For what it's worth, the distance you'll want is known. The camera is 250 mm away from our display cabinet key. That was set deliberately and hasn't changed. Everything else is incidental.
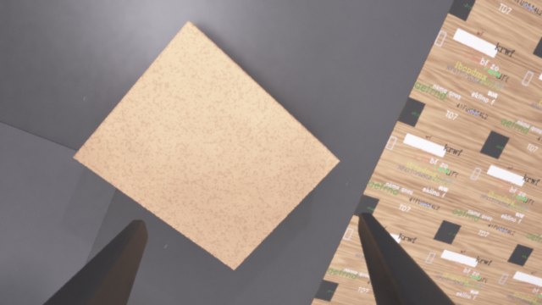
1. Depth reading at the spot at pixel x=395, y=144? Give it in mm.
969
